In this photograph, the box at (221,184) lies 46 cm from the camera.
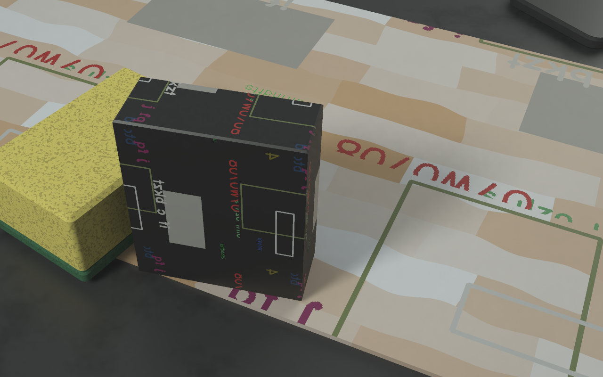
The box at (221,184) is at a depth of 46 cm.
